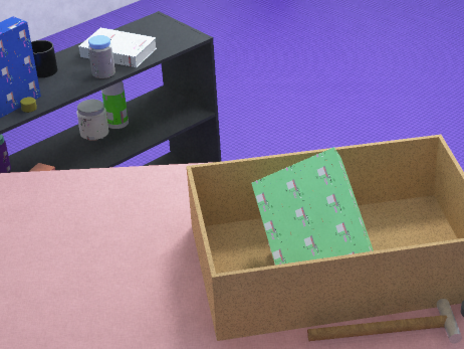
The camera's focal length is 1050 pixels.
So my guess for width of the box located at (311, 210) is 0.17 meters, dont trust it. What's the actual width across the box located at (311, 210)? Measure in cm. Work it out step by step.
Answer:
Distance from the camera ≈ 223.5 cm
Edge pixels: (265, 229), (354, 198)
Size in the image = √((354 − 265)² + (229 − 198)²) = 94 px
True size = distance from the camera × size in the image ÷ focal length = 223.5 × 94 ÷ 1050 = 20.0 cm
